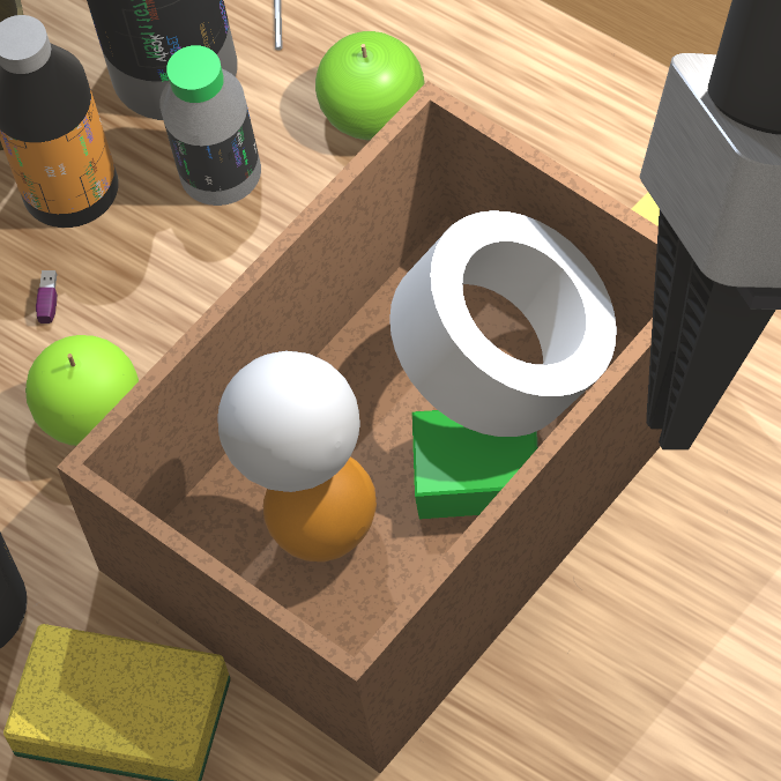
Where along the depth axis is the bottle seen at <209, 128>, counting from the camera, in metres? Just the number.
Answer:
1.68
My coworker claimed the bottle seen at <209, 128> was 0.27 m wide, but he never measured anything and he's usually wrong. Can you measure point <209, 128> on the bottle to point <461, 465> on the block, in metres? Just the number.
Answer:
0.24
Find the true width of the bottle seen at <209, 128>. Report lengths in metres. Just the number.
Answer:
0.05
